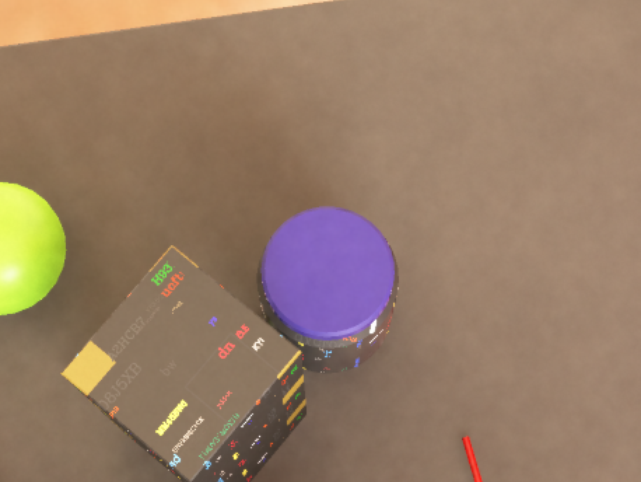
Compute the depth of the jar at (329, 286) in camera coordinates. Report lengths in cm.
85.1 centimeters.
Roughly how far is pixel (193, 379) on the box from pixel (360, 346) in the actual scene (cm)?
18 centimeters.
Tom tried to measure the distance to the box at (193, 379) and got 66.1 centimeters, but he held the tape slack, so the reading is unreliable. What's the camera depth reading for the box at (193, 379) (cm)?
72.4 centimeters.
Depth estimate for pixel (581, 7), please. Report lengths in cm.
101 centimeters.
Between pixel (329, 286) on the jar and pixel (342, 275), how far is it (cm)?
0.9 centimeters.
